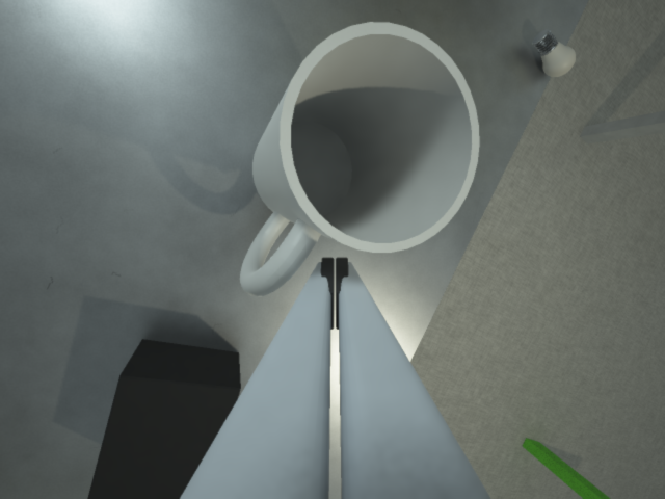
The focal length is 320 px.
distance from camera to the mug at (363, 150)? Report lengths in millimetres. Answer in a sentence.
Relative to the camera, the mug at (363, 150) sits at a depth of 181 millimetres.
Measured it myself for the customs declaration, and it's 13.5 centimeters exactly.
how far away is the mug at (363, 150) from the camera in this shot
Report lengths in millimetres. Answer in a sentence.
The distance from the camera to the mug at (363, 150) is 135 millimetres.
